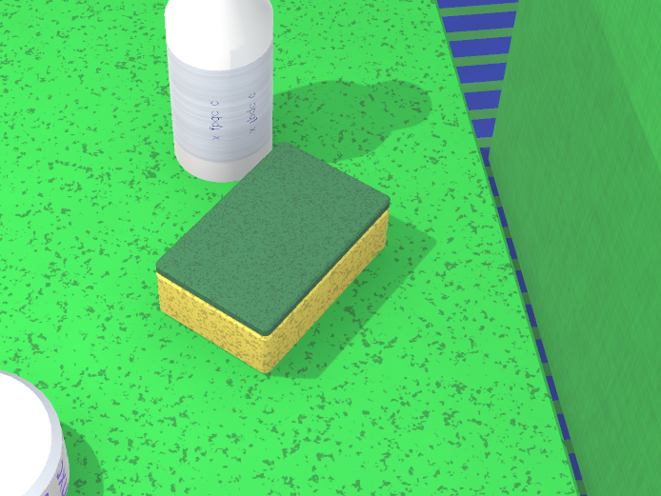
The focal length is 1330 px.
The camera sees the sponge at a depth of 0.624 m.
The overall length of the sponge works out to 0.107 m.
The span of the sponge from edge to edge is 0.073 m.
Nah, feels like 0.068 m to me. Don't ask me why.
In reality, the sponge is 0.073 m wide.
